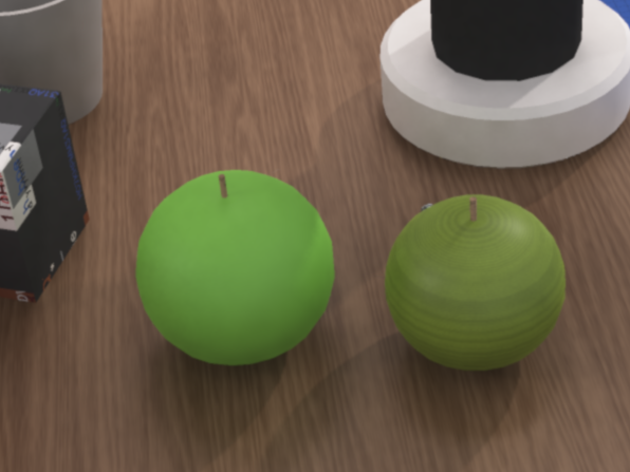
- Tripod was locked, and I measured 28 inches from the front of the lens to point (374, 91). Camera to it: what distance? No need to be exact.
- 28 inches
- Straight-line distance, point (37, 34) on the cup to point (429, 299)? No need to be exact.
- roughly 9 inches
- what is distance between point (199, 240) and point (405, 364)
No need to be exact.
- roughly 4 inches
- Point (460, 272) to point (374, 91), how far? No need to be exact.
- roughly 8 inches
